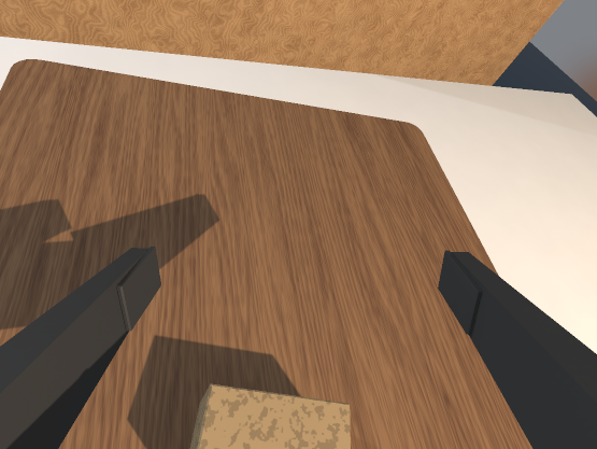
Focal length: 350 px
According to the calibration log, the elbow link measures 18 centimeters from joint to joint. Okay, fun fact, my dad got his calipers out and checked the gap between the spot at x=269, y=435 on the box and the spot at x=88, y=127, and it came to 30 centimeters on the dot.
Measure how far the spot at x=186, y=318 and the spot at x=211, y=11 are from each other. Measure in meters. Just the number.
0.539
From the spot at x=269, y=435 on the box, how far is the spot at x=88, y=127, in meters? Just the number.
0.3
